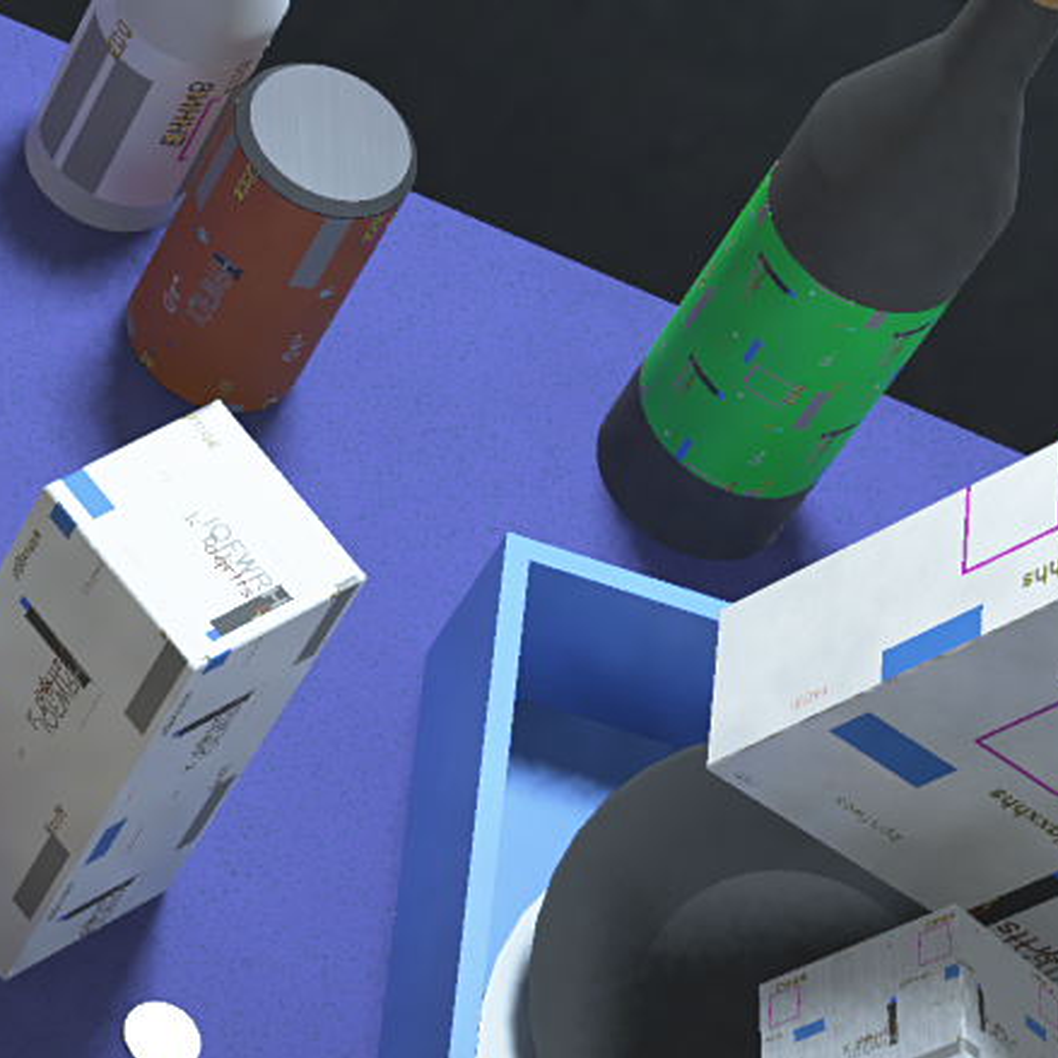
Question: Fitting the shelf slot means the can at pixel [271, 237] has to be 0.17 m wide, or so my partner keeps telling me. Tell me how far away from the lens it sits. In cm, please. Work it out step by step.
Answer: Physical span ≈ 6.5 cm
Edges: (186, 193), (353, 284)
Span in the image = sqrt((353 - 186)^2 + (284 - 193)^2) = 190 px
Focal length ≈ 5630 px
Depth = focal length * physical span / span in the image = 5630 * 6.5 / 190 = 192.6 cm
